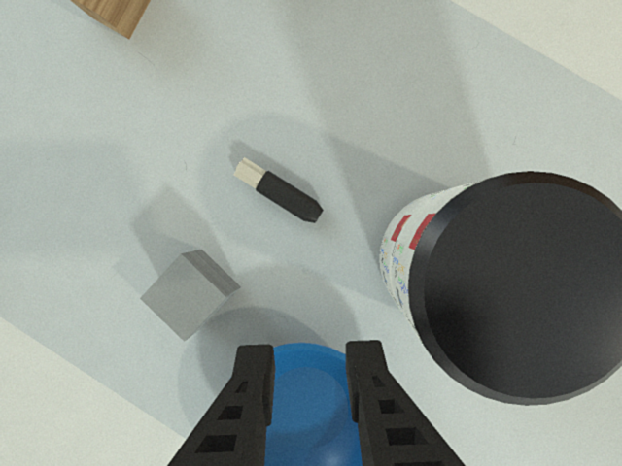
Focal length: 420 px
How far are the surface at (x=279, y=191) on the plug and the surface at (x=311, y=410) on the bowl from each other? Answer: A string stretched from the surface at (x=279, y=191) on the plug to the surface at (x=311, y=410) on the bowl would measure 12.6cm.
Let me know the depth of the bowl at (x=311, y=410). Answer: Relative to the camera, the bowl at (x=311, y=410) sits at a depth of 24.2cm.
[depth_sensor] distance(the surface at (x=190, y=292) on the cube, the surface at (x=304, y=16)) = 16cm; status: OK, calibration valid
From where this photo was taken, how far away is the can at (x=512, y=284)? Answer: Along the camera's viewing axis, the can at (x=512, y=284) is 12.4cm out.
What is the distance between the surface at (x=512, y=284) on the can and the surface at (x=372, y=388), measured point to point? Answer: As the crow flies, the surface at (x=512, y=284) on the can to the surface at (x=372, y=388) is 6.1cm.
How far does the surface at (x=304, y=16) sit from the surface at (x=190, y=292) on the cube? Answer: Going straight from the surface at (x=190, y=292) on the cube to the surface at (x=304, y=16) covers 16cm.
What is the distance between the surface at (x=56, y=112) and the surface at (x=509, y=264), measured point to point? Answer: The distance from the surface at (x=56, y=112) to the surface at (x=509, y=264) is 25cm.
